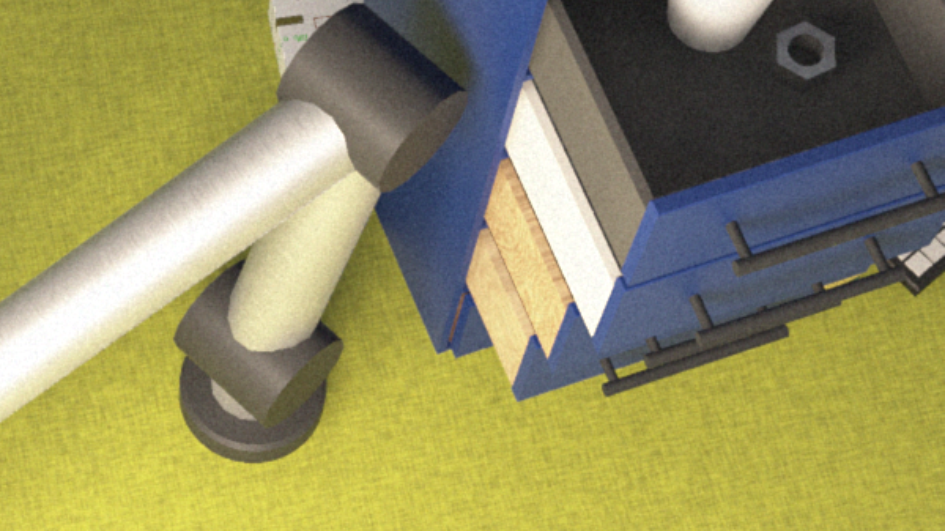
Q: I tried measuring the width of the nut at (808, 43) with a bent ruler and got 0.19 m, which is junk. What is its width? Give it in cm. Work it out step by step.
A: Depth ≈ 182.4 cm
Endpoints: (774, 42), (830, 73)
Span in the image = √((830 - 774)² + (73 - 42)²) = 64 px
Focal length ≈ 2740 px
Real span = depth × span in the image / focal length = 182.4 × 64 / 2740 = 4.3 cm
